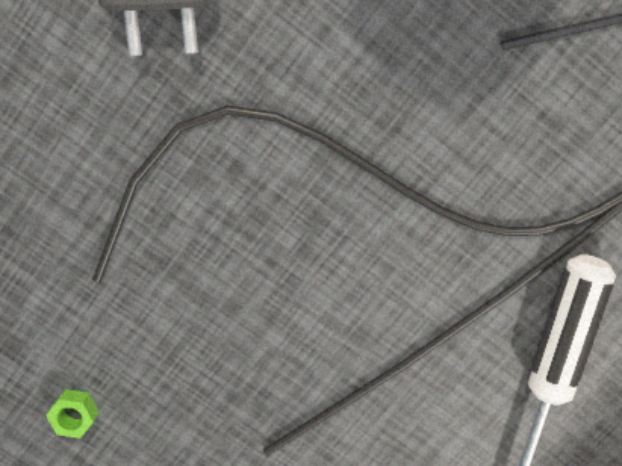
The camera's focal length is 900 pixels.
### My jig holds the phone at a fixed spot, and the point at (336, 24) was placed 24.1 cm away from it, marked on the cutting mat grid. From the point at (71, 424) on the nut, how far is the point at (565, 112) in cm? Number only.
17.5

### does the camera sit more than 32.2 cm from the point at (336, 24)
No

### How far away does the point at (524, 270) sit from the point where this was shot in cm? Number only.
26

